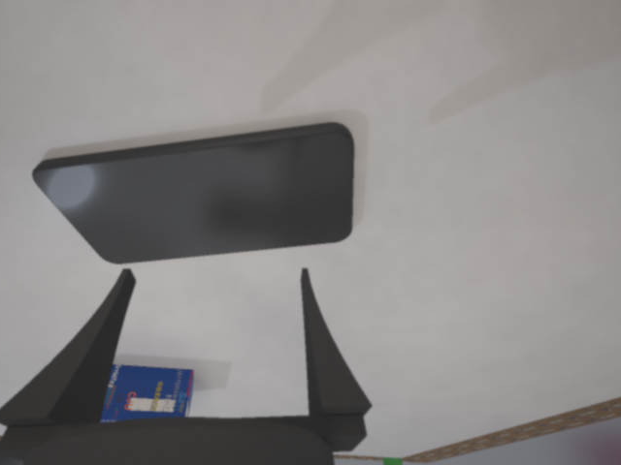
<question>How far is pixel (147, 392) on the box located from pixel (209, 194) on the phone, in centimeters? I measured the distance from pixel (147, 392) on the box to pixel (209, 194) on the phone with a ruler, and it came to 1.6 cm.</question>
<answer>About 26.8 cm, going by the photo. Is 1.6 cm a typo?</answer>
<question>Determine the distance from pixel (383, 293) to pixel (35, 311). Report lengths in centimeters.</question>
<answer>28.2 cm</answer>
